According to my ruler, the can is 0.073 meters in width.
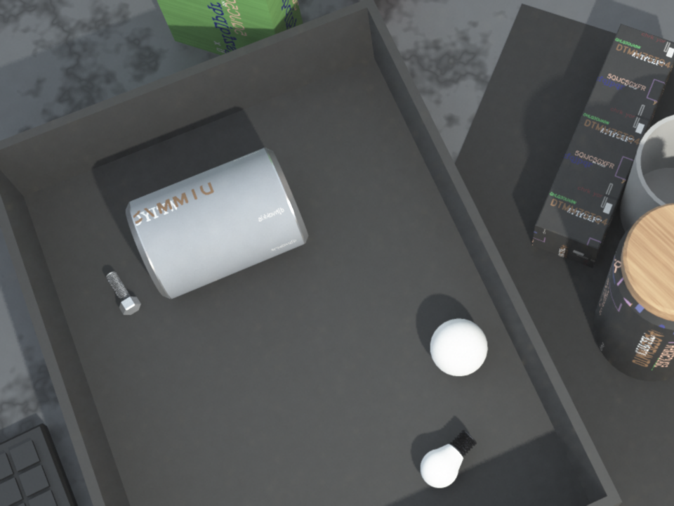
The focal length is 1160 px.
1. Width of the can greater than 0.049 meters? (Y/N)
Y.
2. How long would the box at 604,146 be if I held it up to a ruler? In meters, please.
0.184
